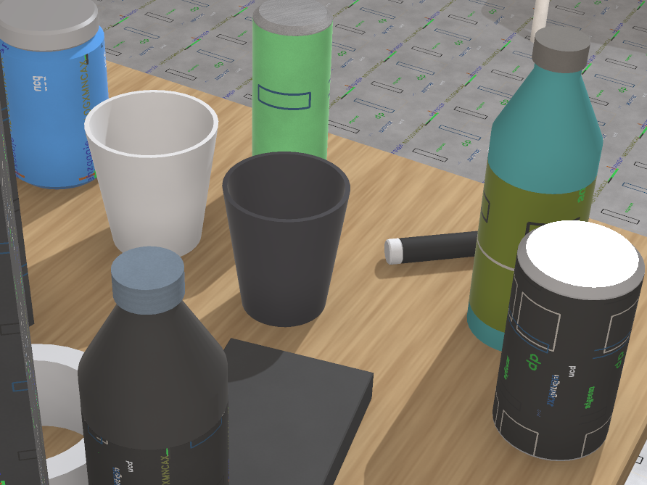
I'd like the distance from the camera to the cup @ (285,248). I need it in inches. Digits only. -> 29
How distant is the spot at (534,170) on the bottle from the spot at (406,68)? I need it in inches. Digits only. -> 74
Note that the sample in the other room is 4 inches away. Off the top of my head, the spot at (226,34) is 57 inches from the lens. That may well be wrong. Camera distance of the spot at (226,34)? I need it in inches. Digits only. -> 104
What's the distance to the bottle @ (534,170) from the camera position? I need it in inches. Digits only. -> 27
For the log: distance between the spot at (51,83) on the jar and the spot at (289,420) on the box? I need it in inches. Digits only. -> 12
